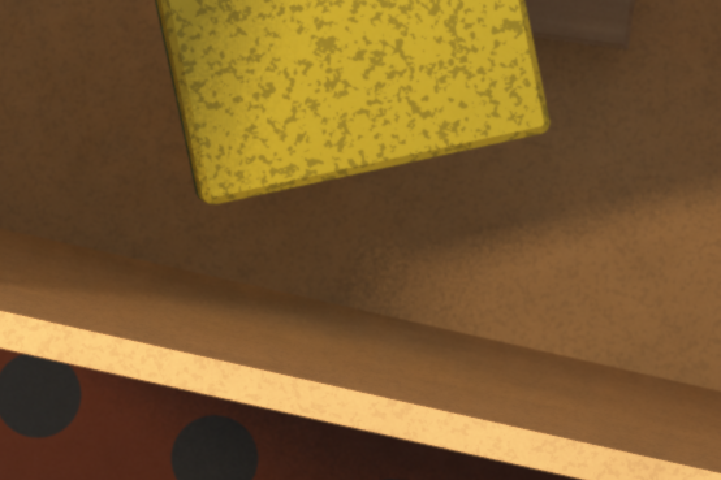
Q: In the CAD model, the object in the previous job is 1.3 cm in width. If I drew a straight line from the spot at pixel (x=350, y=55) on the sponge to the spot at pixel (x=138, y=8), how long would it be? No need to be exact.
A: approx. 11 cm
